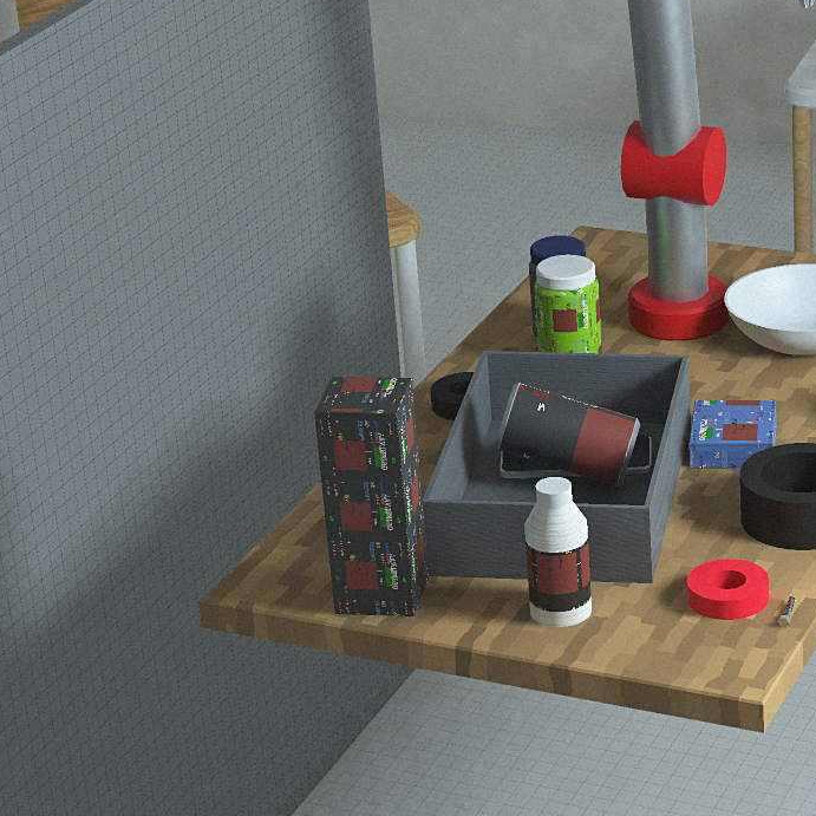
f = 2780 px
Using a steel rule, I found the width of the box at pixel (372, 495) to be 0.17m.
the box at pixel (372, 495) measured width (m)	0.17
